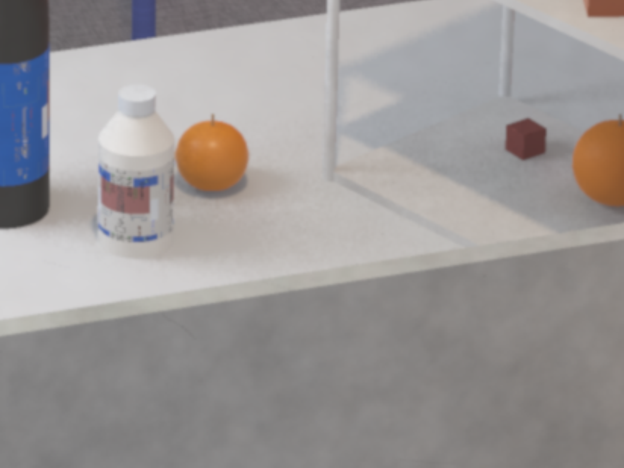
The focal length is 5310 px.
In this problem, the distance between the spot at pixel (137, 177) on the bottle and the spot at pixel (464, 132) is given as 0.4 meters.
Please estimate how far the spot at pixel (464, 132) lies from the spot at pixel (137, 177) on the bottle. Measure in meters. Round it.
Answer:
It comes to 0.4 meters.
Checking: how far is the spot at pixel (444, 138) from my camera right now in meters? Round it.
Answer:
That's 5.1 meters.
